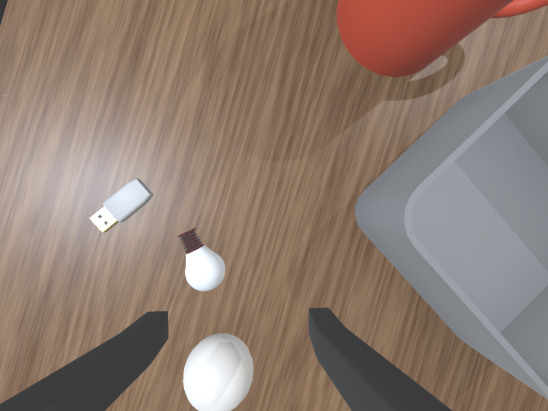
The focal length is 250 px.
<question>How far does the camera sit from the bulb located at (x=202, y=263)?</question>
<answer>About 5.7 in.</answer>
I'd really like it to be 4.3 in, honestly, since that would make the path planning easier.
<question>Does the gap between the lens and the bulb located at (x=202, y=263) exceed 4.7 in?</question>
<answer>Yes.</answer>
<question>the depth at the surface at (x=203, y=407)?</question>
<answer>About 5.1 in.</answer>
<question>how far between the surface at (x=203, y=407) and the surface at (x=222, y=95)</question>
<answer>About 7 in.</answer>
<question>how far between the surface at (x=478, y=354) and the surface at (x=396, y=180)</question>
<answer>About 5.9 in.</answer>
